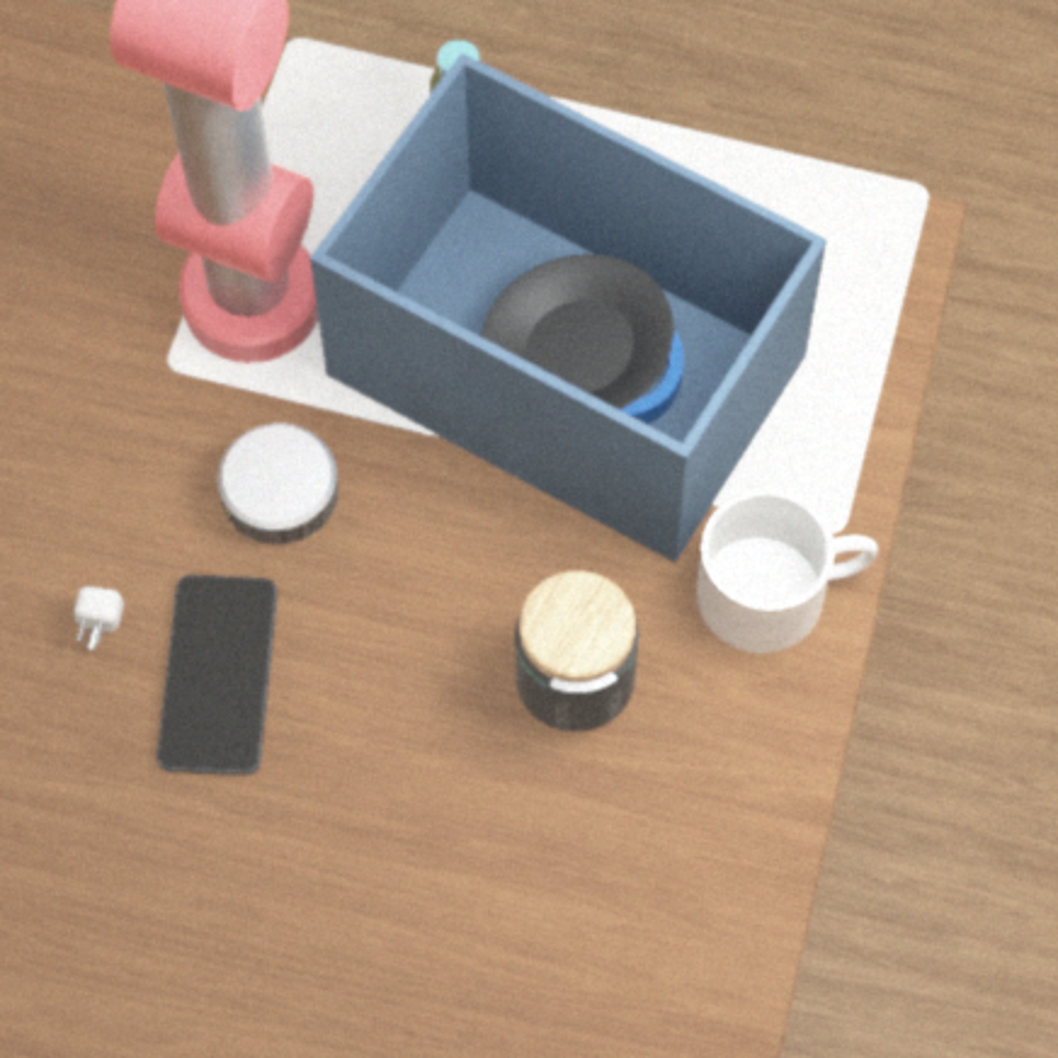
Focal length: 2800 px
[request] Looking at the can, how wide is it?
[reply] 0.08 m
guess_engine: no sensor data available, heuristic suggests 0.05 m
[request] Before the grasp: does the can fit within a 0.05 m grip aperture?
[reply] No
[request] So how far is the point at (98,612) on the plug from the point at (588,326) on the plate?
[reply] 0.41 m
